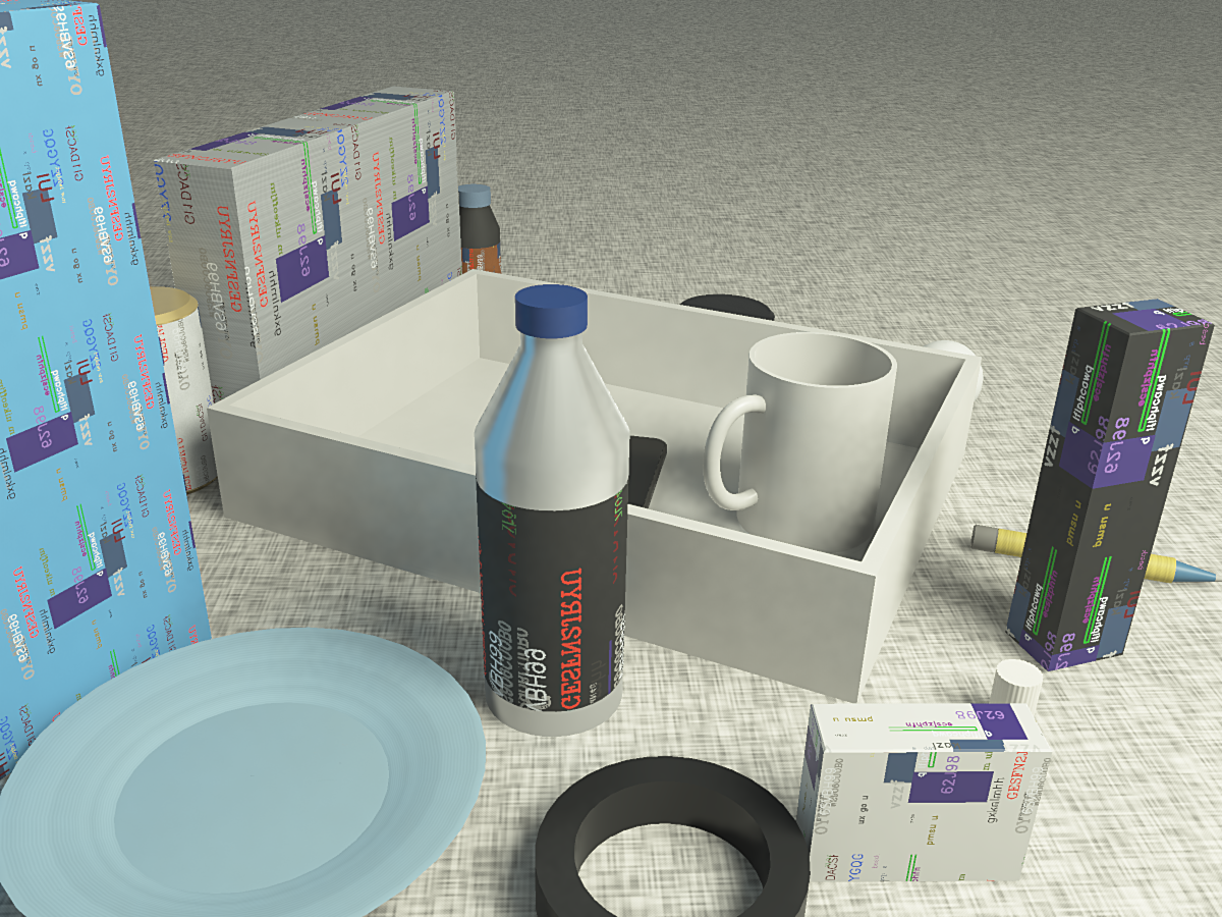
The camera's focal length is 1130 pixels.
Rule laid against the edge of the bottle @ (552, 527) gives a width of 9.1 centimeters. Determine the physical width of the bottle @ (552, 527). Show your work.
Real size ≈ 9.1 cm, as given
Answer: 9.1 cm
